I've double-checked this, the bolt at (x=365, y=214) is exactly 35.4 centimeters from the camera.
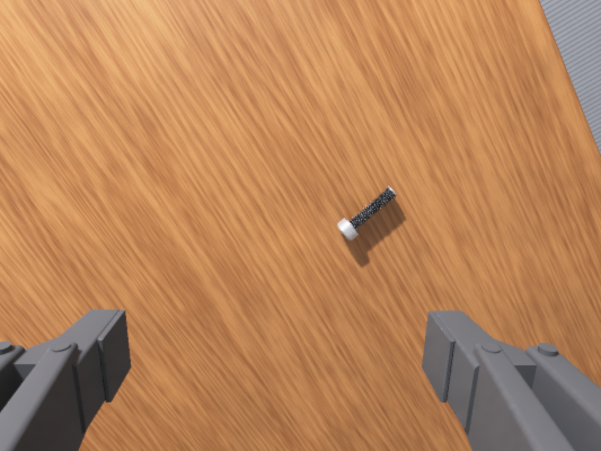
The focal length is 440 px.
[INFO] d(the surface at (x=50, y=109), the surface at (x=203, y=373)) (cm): 25.6
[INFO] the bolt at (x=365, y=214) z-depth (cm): 35.4
